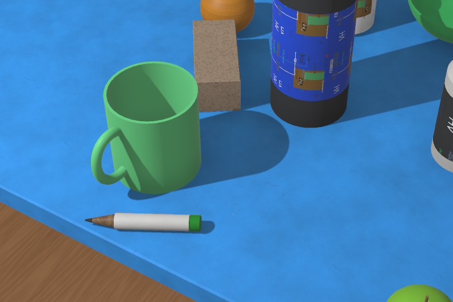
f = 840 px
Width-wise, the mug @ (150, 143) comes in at 9.4 cm.
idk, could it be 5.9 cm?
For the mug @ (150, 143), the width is 9.4 cm.
